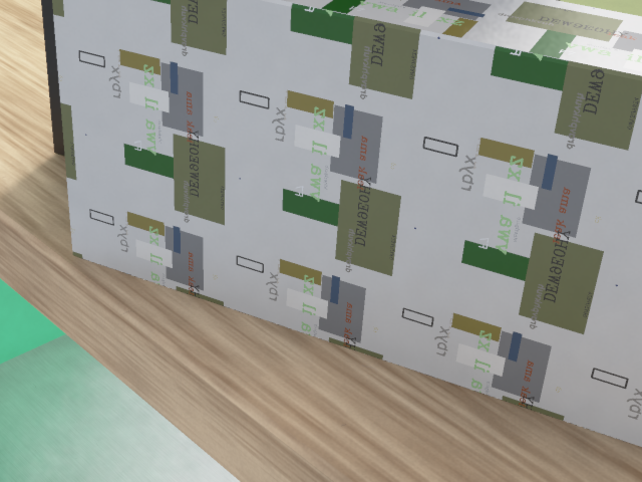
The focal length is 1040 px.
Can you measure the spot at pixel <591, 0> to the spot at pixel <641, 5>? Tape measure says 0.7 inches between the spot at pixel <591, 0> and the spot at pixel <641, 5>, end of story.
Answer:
It comes to 0.7 inches.
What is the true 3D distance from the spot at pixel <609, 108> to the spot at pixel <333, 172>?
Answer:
2.3 inches
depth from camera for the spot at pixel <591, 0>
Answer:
That's 15.1 inches.
